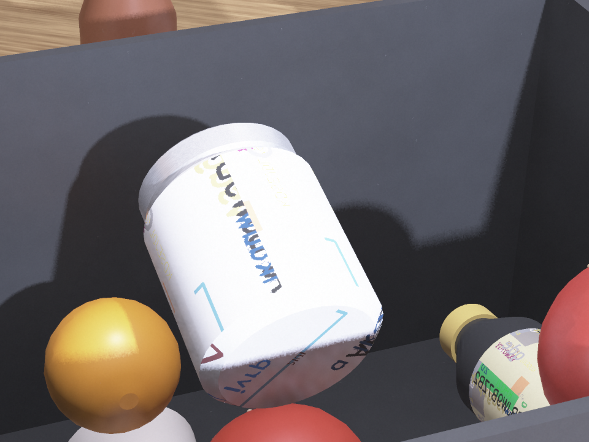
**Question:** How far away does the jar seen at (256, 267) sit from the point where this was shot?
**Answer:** About 551 mm.

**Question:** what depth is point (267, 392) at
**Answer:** About 583 mm.

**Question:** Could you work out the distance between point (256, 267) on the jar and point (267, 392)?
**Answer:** About 62 mm.

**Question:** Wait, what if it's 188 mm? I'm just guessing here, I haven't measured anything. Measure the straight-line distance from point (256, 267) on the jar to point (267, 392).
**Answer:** About 62 mm.

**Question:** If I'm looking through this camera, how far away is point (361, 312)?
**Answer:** About 562 mm.

